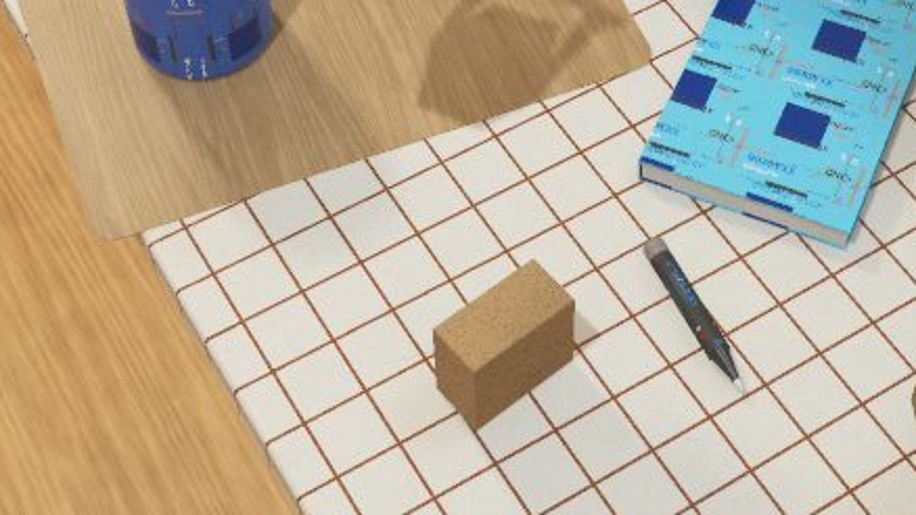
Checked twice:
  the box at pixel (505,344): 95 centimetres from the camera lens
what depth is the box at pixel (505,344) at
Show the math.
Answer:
Distance from the camera = 95.0 cm (as stated)
So the depth is 95.0 cm.
